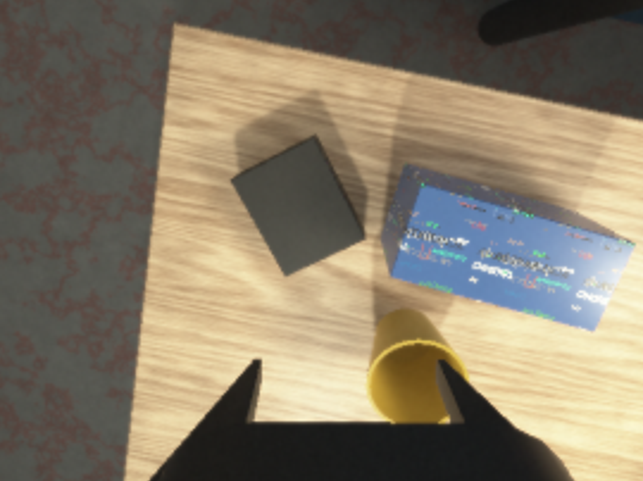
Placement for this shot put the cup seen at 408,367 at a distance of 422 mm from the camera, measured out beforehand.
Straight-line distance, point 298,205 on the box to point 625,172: 265 mm.
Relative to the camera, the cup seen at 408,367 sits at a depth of 422 mm.
